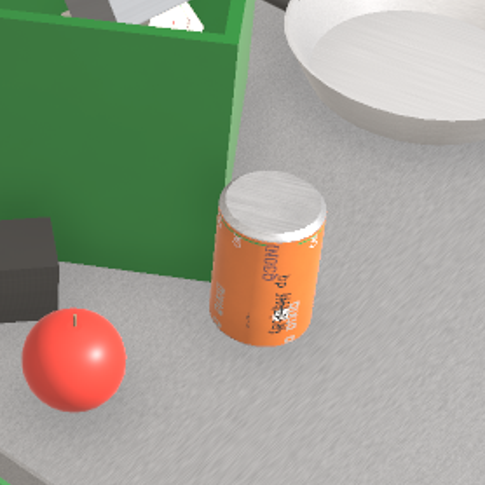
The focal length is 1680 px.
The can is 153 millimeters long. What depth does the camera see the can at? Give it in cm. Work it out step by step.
Actual size = 15.3 cm (given)
Endpoints: (258, 346), (276, 171)
Size in the image = √((276 - 258)² + (346 - 171)²) = 176 px
Distance = focal length · actual size / size in the image = 1680 · 15.3 / 176 = 146.0 cm
